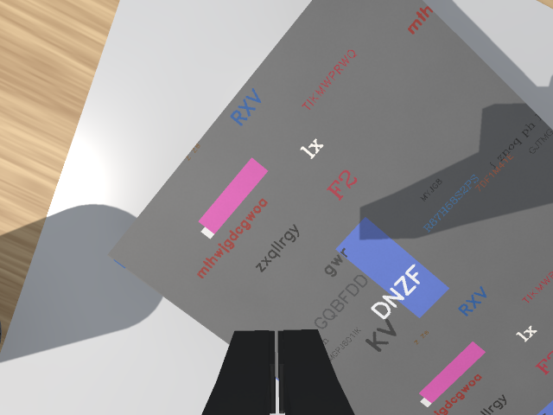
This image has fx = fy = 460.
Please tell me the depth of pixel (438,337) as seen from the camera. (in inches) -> 7
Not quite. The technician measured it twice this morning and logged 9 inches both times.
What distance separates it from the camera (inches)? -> 9
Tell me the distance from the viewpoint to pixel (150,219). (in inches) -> 8
